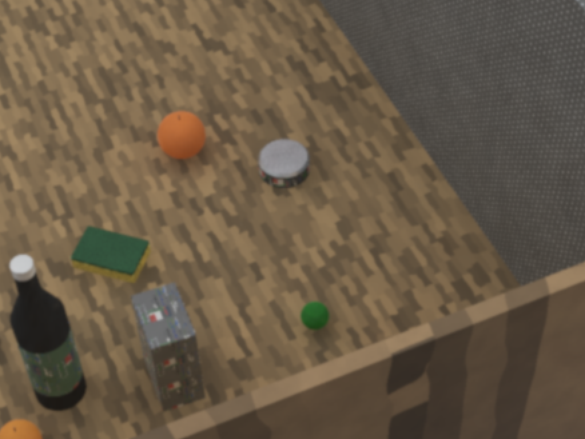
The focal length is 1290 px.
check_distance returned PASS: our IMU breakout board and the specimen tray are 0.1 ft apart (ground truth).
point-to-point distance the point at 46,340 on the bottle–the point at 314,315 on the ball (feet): 1.3
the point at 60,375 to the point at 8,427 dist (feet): 0.3
